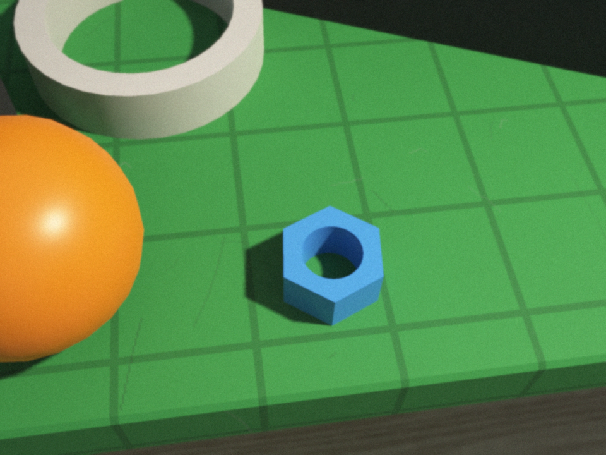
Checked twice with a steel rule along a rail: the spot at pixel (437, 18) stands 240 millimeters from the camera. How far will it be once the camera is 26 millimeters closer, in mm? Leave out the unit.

214

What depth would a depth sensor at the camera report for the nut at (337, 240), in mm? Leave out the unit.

193

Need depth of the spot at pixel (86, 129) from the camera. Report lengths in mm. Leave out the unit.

222

